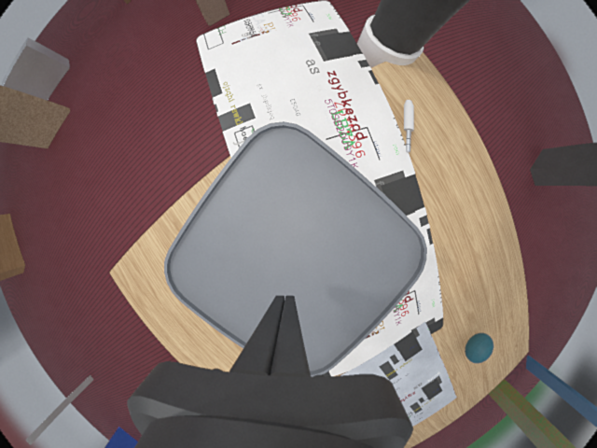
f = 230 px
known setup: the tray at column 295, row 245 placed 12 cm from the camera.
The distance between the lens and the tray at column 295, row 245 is 12 cm.
